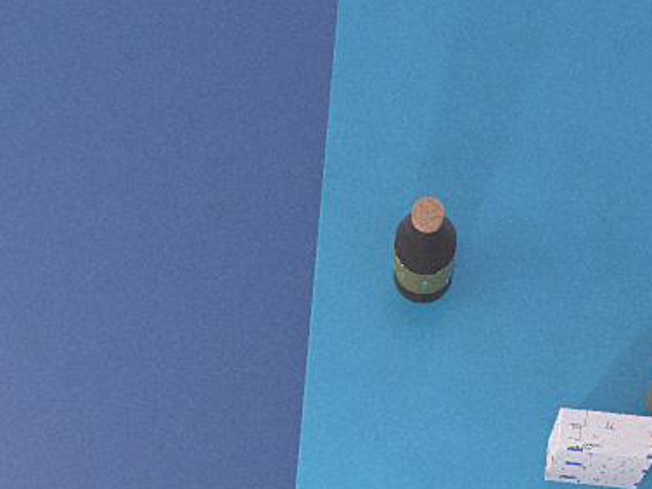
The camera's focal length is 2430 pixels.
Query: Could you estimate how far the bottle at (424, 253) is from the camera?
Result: 232 cm
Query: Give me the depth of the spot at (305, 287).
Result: 311 cm
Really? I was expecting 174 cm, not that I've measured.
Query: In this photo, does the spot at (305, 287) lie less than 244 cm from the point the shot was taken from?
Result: no
